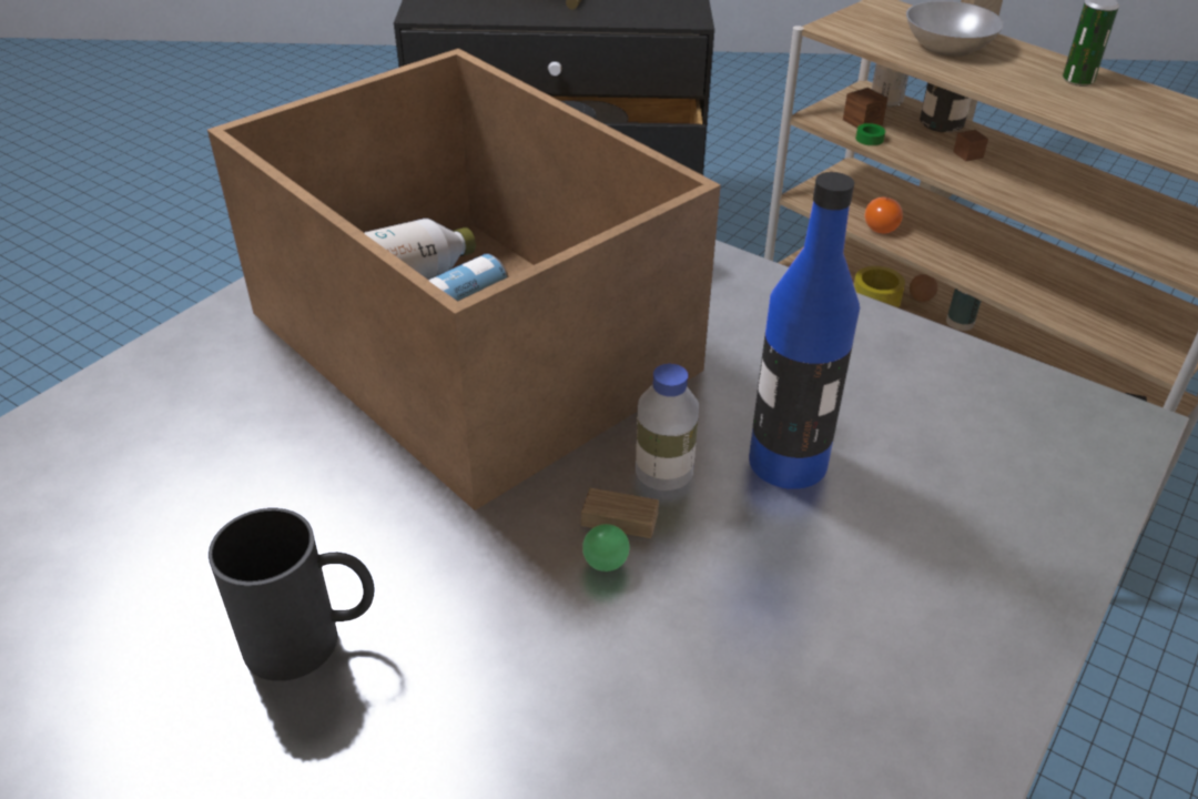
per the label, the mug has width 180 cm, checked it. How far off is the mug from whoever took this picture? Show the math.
180 cm can't be right, so I'll go by the picture.
Physical size ≈ 12.5 cm
Endpoints: (212, 538), (336, 641)
Size in the image = √((336 - 212)² + (641 - 538)²) = 161 px
Focal length ≈ 1080 px
Distance = focal length × physical size / size in the image = 1080 × 12.5 / 161 = 83.9 cm
